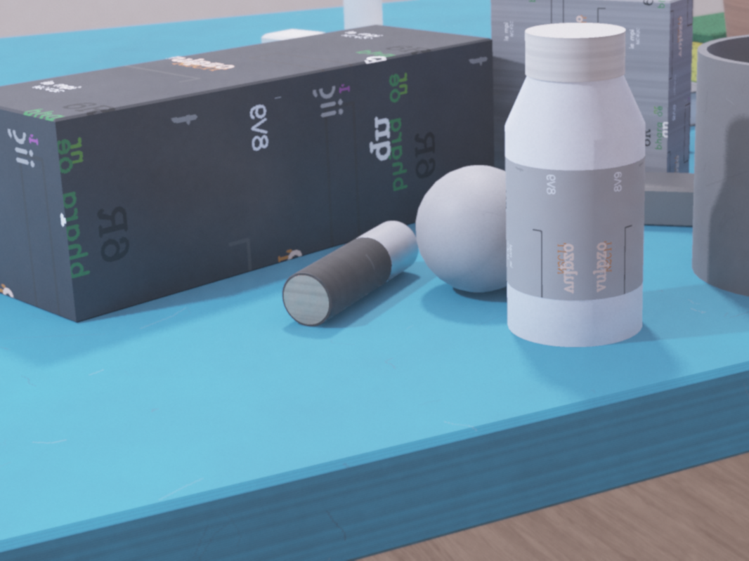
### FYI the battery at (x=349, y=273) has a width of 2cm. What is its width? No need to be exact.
For the battery at (x=349, y=273), the width is 2cm.

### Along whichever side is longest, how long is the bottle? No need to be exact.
The true length of the bottle, not its pixel size, is 11cm.

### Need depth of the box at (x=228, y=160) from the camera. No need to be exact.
Measured from the camera, the box at (x=228, y=160) is 58cm away.

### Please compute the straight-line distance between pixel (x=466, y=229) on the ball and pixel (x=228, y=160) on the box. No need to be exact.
Straight-line distance, pixel (x=466, y=229) on the ball to pixel (x=228, y=160) on the box: 10cm.

